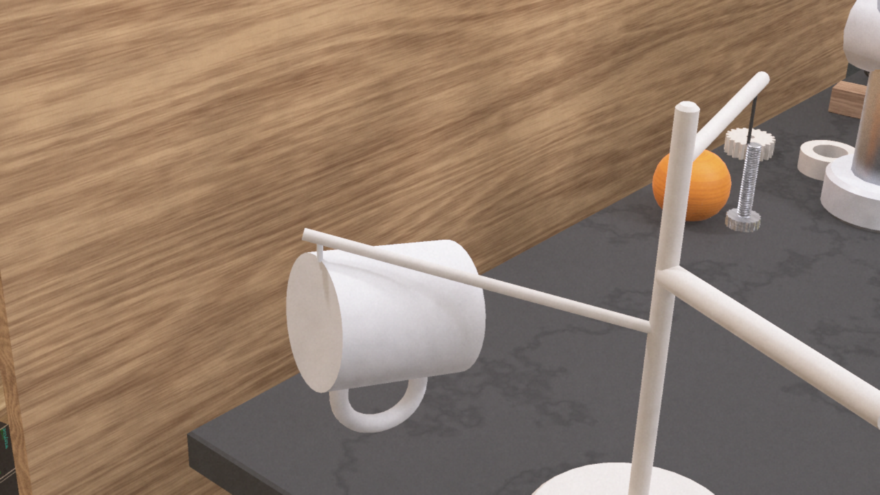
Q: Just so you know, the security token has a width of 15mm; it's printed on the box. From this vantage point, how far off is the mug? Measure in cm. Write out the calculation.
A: Real size ≈ 9.4 cm
Edge pixels: (287, 324), (461, 371)
Size in pixels = sqrt((461 - 287)^2 + (371 - 324)^2) = 180 px
Focal length ≈ 1280 px
Distance = focal length * real size / size in pixels = 1280 * 9.4 / 180 = 66.8 cm
